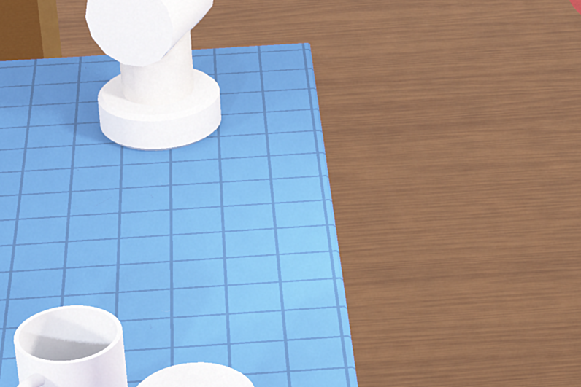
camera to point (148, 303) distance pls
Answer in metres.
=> The camera is 1.7 metres from point (148, 303).
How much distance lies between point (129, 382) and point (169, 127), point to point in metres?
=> approx 0.4 metres
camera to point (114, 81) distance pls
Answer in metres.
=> Approximately 2 metres.
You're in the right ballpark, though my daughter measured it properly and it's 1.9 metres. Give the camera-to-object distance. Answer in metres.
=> I'll go with the given 1.9 metres.
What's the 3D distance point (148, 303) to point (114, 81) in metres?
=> It comes to 0.3 metres.
